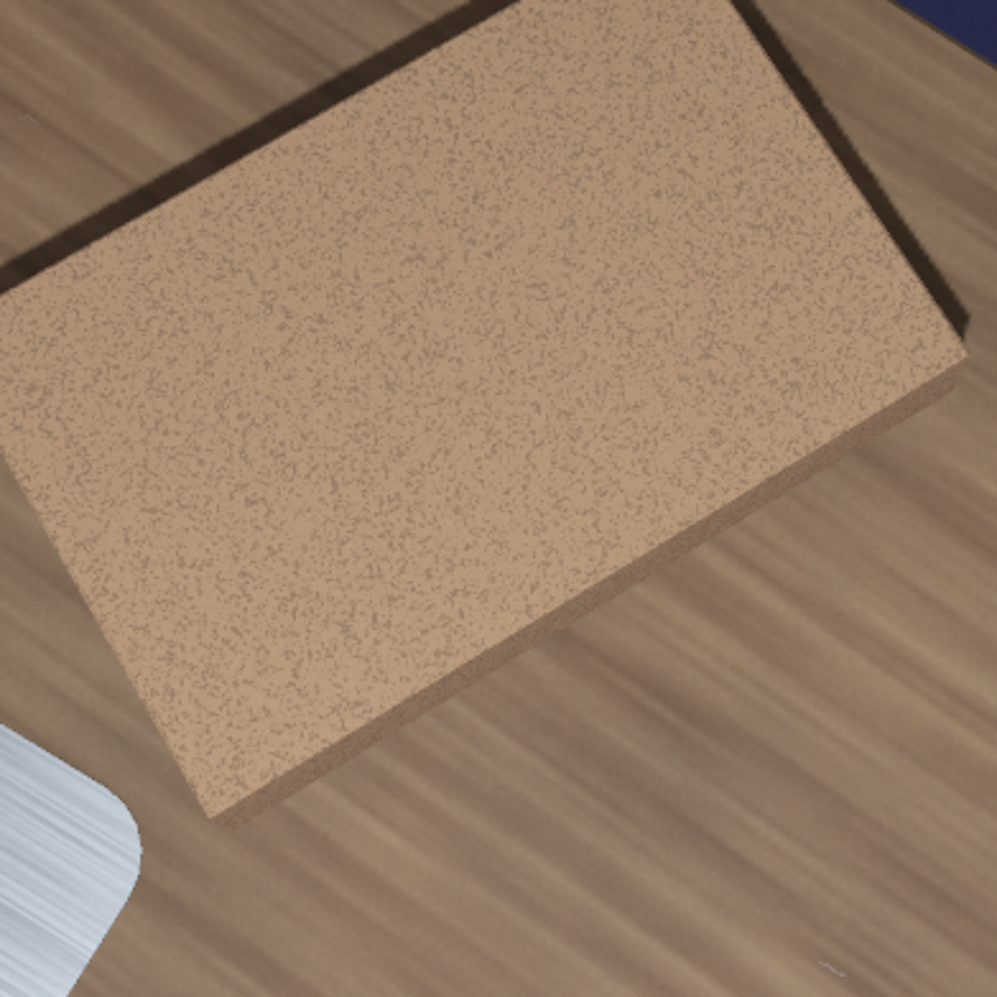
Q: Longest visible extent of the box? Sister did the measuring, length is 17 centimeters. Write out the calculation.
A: Real size = 17.0 cm, as given
Answer: 17.0 cm
